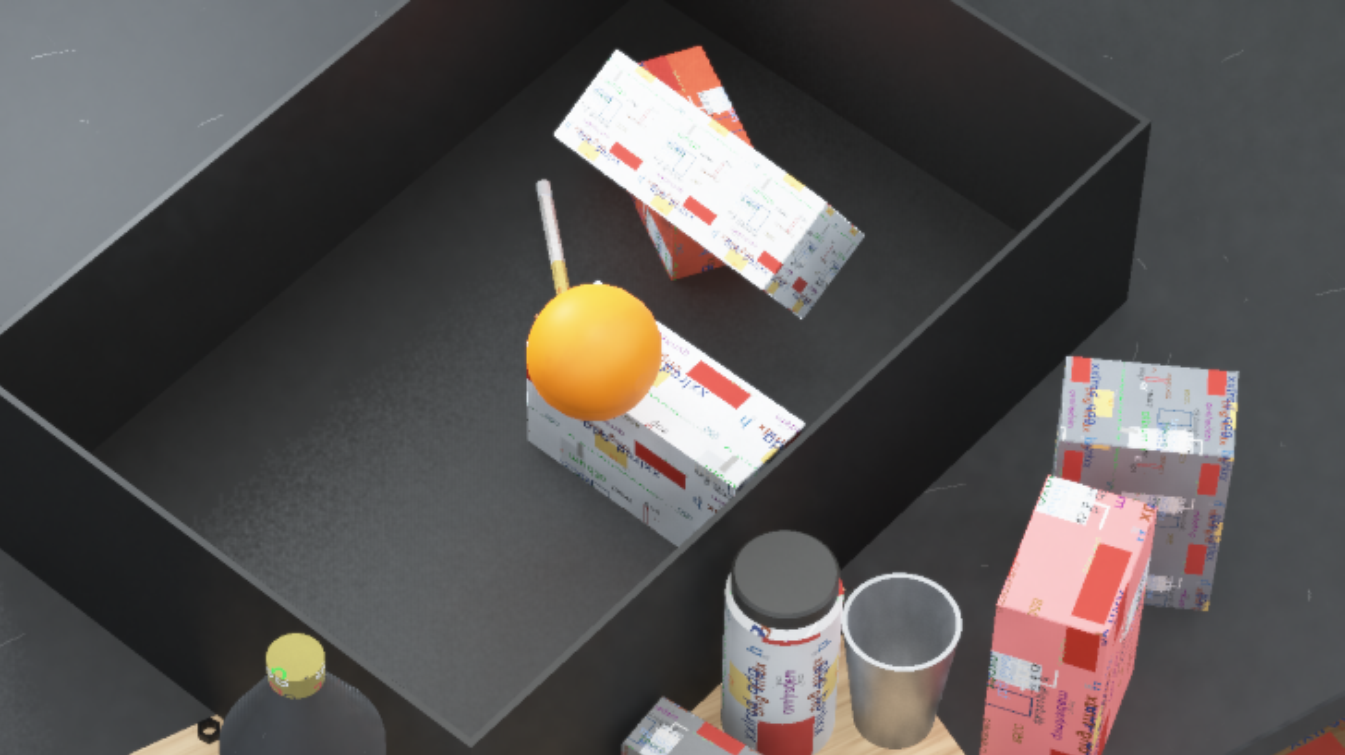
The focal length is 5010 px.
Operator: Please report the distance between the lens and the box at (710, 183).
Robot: 296 cm
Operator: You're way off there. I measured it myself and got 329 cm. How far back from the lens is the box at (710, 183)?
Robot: 329 cm
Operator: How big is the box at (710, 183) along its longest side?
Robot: 21 cm
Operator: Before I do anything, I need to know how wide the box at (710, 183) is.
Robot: 7 cm
